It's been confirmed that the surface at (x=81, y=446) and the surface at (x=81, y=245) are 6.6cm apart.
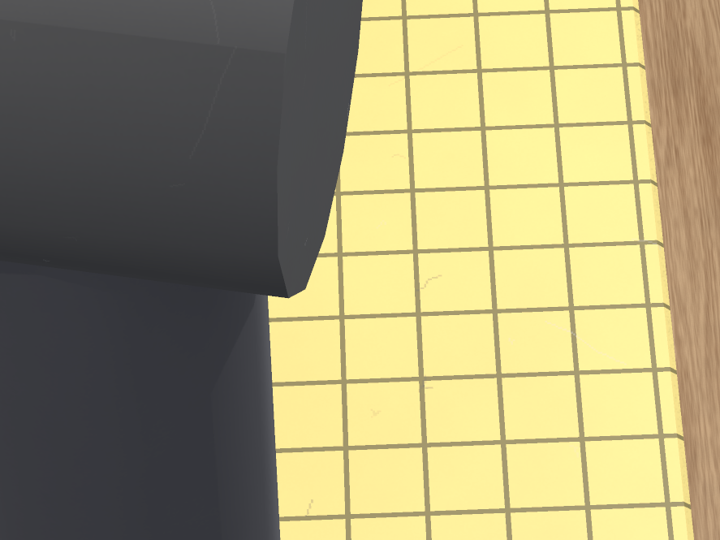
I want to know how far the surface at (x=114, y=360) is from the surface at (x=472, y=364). 37.3cm
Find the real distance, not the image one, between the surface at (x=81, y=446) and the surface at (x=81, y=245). 6.6cm
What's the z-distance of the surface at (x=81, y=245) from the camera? 48.4cm
